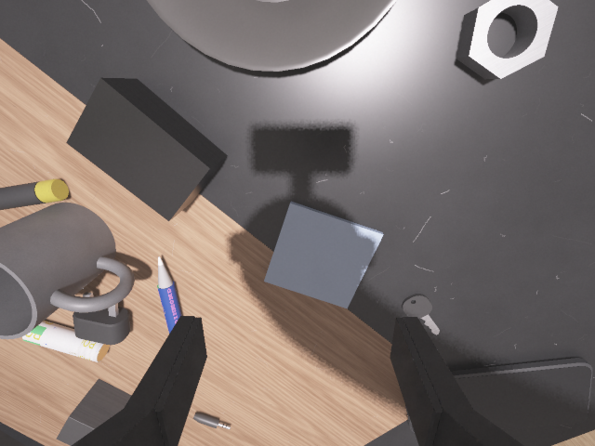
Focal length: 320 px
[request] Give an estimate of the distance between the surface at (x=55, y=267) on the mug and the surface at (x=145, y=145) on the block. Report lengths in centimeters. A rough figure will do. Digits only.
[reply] 10
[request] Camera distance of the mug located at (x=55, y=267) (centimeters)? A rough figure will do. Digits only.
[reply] 21
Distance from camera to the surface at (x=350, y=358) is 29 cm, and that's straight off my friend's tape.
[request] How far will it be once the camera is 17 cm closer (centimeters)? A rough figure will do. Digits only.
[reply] 12
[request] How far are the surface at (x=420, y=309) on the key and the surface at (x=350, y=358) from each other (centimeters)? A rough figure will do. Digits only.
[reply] 8
